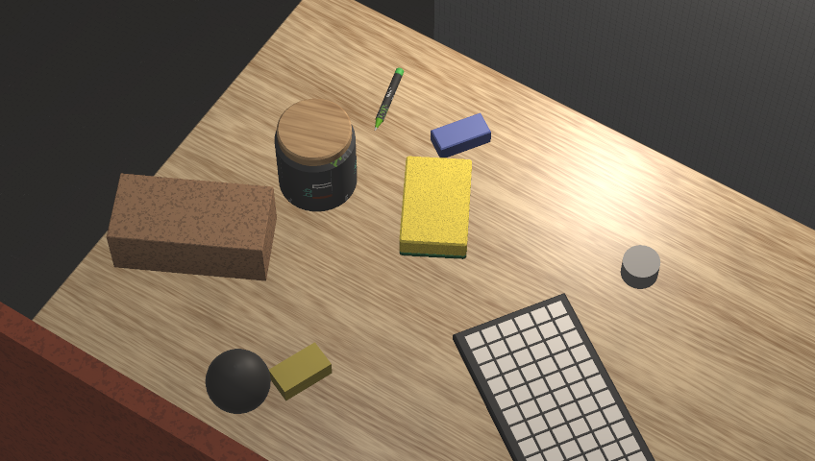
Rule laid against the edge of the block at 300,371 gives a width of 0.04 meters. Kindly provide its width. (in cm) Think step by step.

Actual size: about 4.0 cm (from the question)
Answer: 4.0 cm
